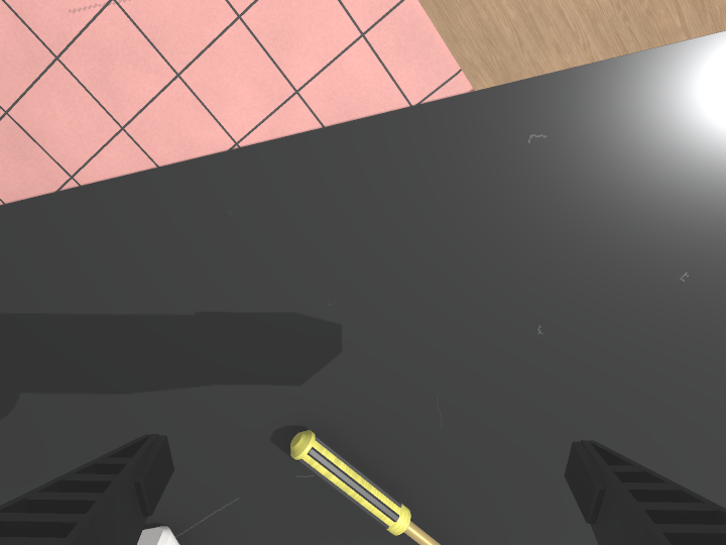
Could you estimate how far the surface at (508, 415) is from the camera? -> 198 mm.
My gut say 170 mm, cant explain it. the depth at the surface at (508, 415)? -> 198 mm.
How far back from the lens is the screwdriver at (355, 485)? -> 198 mm.
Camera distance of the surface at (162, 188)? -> 160 mm.
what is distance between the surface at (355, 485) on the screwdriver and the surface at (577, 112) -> 169 mm.
